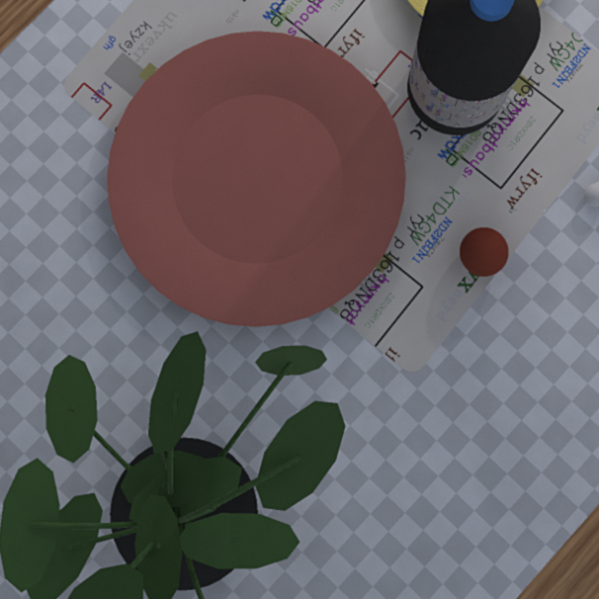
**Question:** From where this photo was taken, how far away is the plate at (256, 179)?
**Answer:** Its depth is about 127.5 centimeters.

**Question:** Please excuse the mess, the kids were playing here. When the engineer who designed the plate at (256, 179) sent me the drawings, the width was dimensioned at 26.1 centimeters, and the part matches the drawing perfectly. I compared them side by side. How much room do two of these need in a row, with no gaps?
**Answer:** Going by the figure you gave, it's 52.2 centimeters.

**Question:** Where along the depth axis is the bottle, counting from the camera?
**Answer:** The camera is 103.3 centimeters from the bottle.

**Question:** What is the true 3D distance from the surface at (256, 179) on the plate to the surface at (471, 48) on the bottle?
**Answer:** I get 31.2 centimeters.

